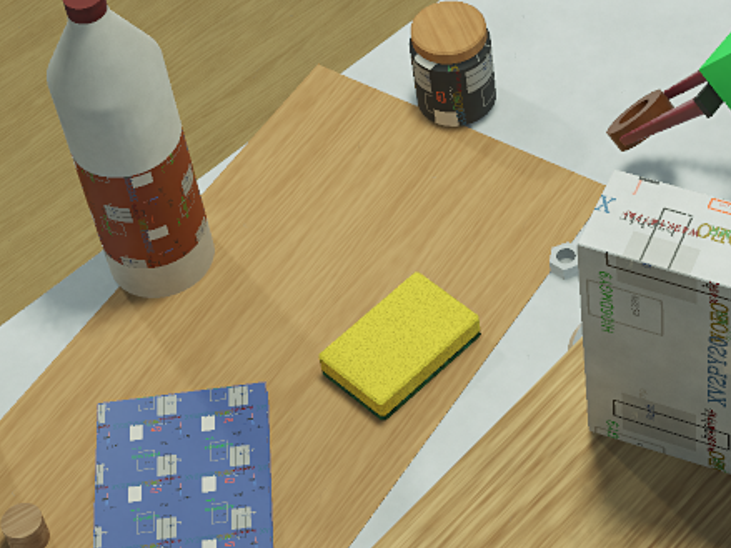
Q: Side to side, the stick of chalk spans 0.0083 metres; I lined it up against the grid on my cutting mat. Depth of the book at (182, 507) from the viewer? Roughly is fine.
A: 1.6 metres, roughly.
